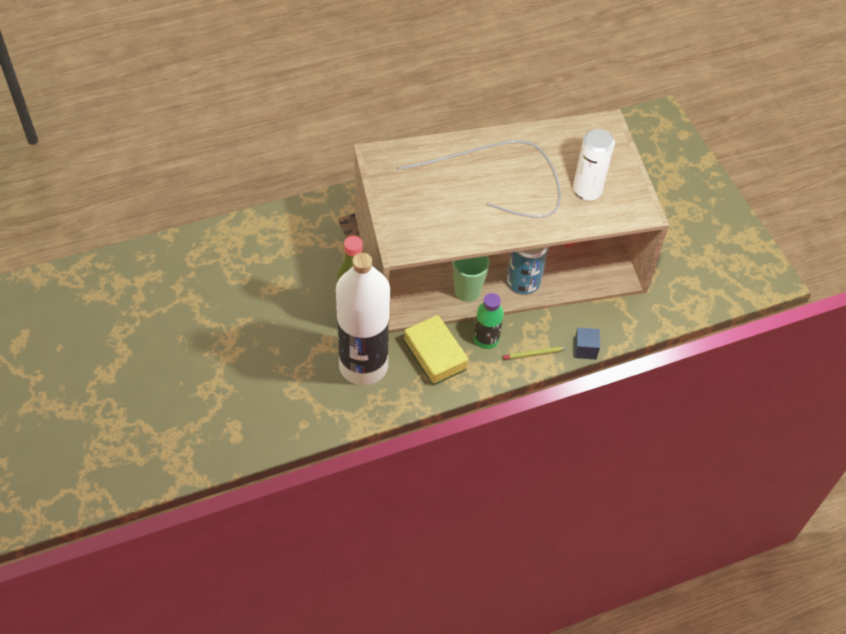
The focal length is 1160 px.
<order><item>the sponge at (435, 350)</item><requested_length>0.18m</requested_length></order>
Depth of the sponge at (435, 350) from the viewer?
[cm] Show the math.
Physical span ≈ 11.6 cm
Opposite edges: (418, 323), (453, 376)
Span in the image = sqrt((453 - 418)^2 + (376 - 323)^2) = 64 px
Distance = focal length * physical span / span in the image = 1160 * 11.6 / 64 = 210.2 cm
